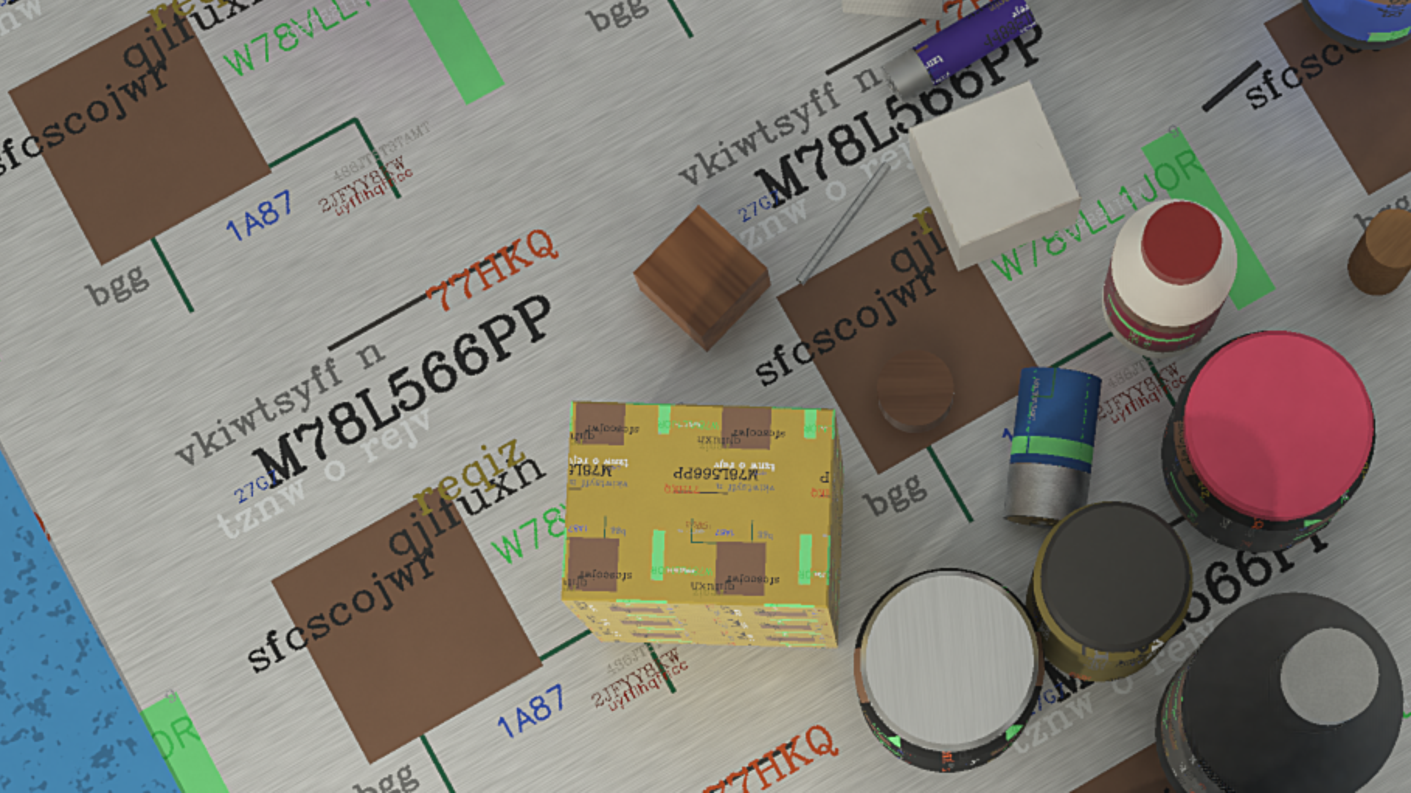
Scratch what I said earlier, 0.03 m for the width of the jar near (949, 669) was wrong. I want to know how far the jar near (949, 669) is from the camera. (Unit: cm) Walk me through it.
Physical size ≈ 7.0 cm
Edge pixels: (854, 670), (1043, 670)
Apparent size = 1043 - 854 = 189 px
Focal length ≈ 3670 px
Distance from the camera = focal length × physical size / apparent size = 3670 × 7.0 / 189 = 135.9 cm
